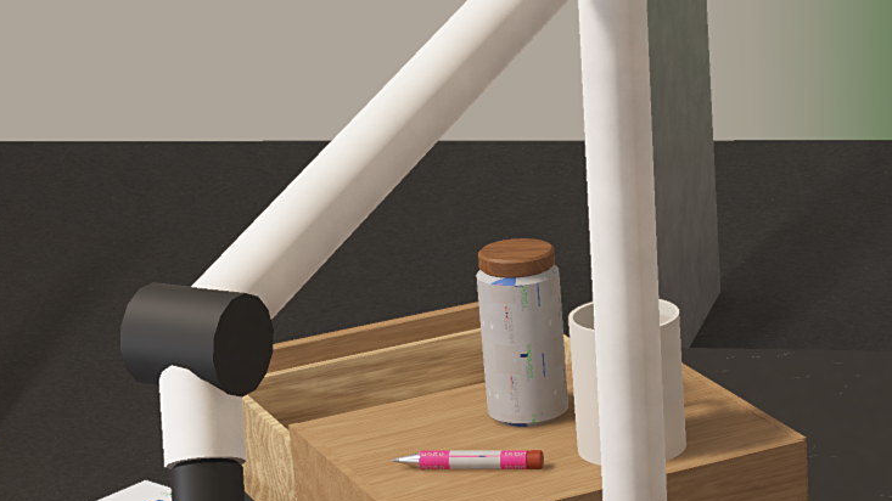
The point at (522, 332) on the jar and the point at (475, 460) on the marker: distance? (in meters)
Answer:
0.12 m.
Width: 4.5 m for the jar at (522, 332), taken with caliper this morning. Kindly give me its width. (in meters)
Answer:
Roughly 0.06 m. The 4.5 m figure must have the wrong number or unit.
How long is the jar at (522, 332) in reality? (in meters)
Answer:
0.15 m.
